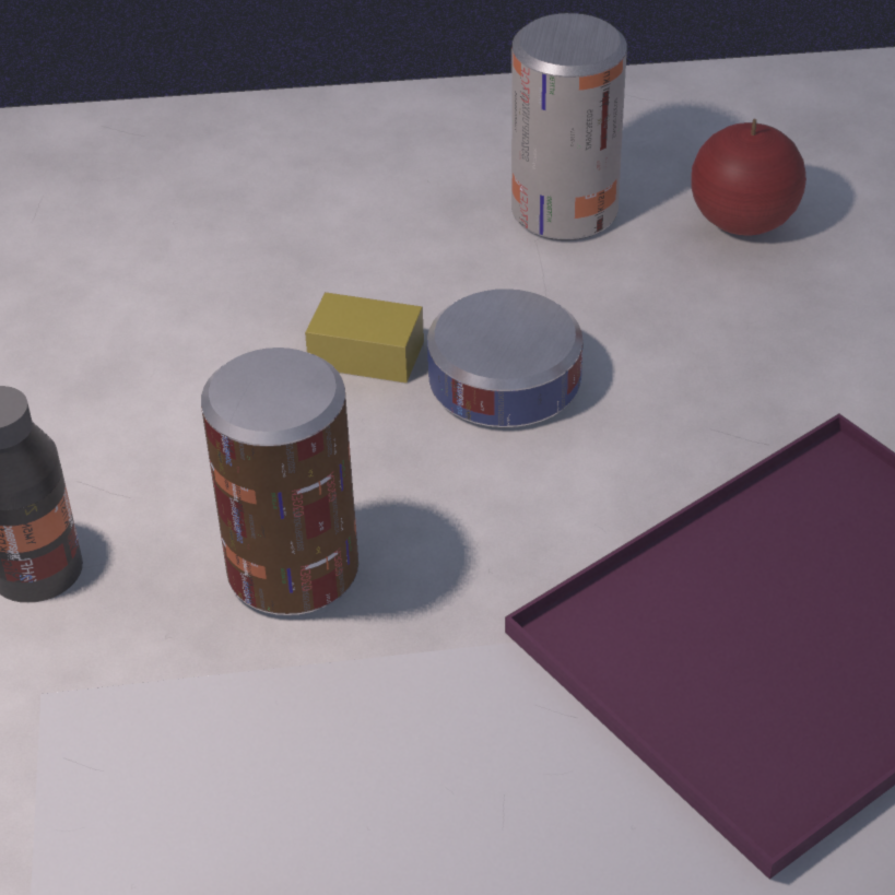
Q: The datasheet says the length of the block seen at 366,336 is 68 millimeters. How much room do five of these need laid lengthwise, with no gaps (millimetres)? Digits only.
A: 340
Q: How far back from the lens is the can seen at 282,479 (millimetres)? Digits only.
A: 855
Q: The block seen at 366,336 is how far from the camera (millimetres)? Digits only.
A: 1043
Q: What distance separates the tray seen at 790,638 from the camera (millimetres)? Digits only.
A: 906
